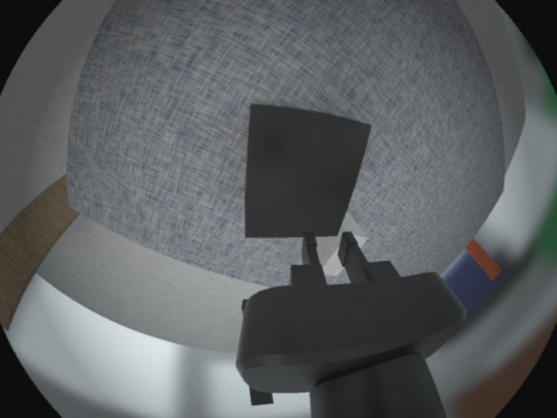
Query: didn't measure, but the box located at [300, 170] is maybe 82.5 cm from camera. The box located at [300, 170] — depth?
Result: 20.7 cm
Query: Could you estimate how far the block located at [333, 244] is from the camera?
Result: 32.9 cm
